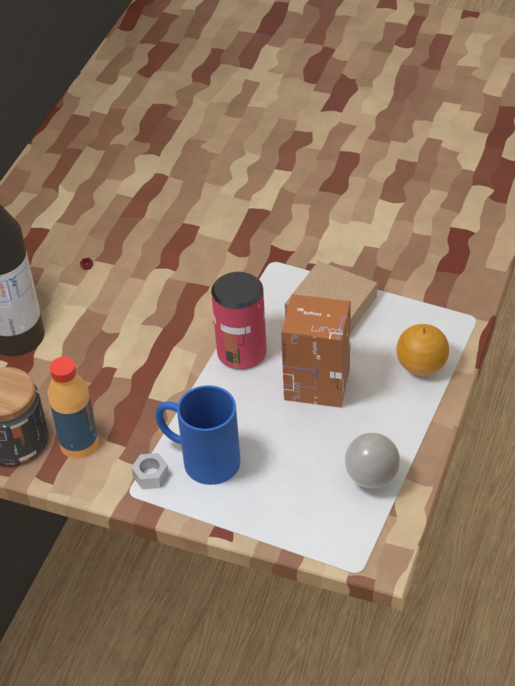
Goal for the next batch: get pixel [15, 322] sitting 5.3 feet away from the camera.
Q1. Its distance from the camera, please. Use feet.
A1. 5.8 feet

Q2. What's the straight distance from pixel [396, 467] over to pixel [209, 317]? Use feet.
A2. 1.2 feet

